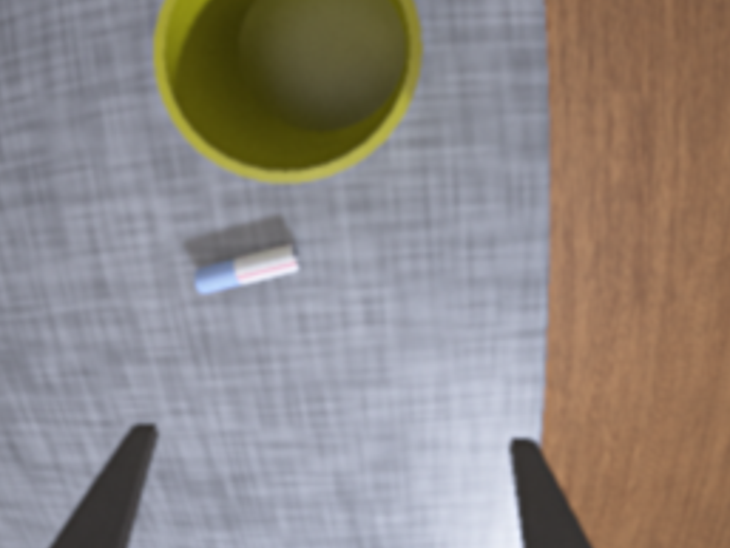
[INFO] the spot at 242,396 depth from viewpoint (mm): 281
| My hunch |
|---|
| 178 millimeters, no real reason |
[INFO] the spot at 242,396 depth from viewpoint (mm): 281
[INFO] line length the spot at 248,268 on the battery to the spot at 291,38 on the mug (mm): 93
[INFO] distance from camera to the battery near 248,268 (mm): 247
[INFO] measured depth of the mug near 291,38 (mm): 220
